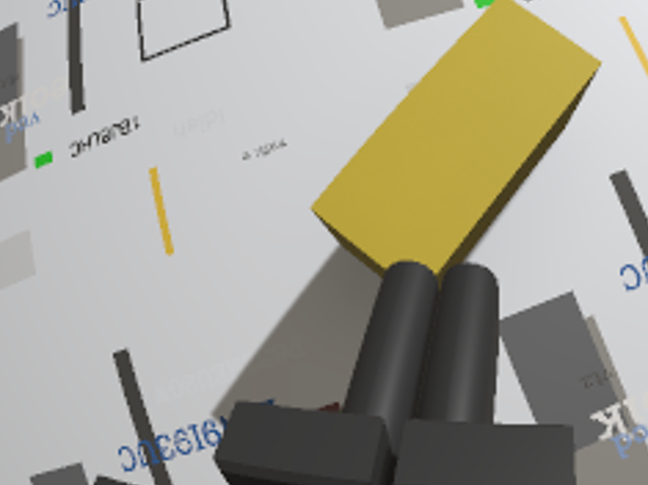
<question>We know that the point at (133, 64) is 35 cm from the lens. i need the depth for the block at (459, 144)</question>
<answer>22.3 cm</answer>
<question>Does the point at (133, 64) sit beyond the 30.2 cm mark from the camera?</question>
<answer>yes</answer>
